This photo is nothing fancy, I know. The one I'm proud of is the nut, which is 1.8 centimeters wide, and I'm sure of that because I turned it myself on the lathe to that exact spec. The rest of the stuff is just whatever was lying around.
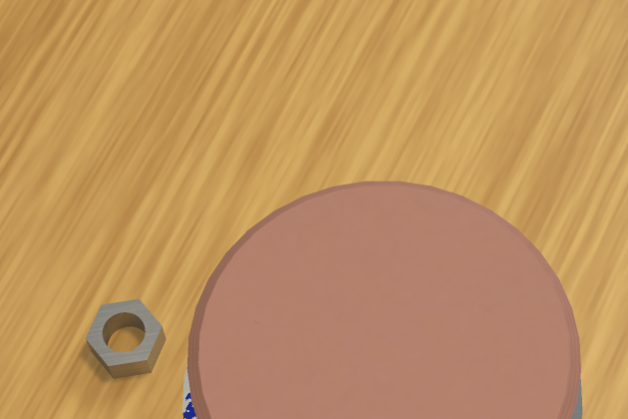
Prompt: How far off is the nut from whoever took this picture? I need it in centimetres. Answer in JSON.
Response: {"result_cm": 36.2}

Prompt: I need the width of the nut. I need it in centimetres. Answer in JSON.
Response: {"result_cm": 1.8}

